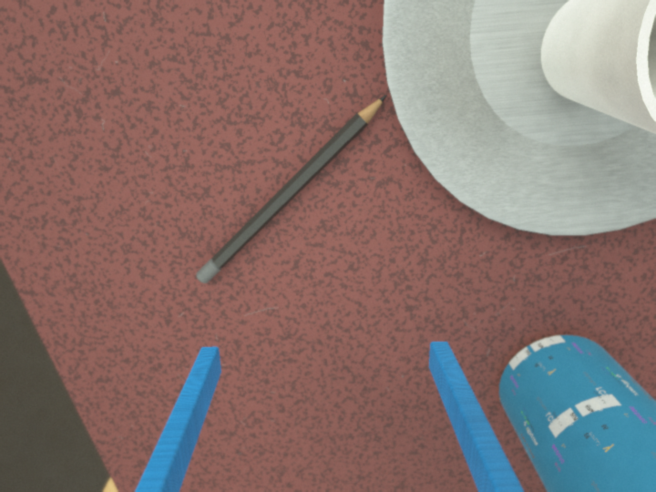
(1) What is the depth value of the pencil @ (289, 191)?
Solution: 0.229 m
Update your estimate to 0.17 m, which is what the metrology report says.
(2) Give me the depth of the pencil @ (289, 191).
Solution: 0.17 m
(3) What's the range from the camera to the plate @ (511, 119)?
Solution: 0.164 m
